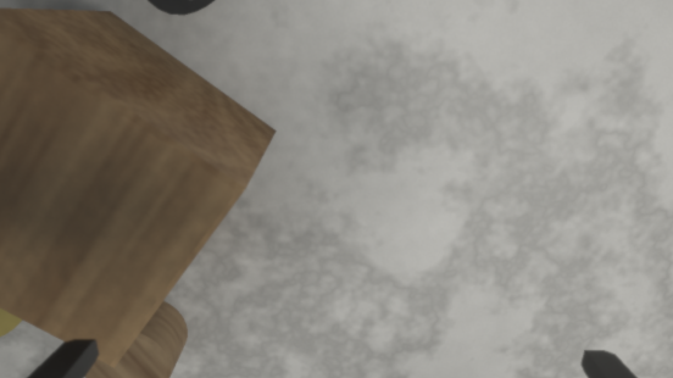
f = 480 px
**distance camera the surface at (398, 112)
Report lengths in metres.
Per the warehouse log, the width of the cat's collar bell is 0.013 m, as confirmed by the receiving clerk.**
0.167 m

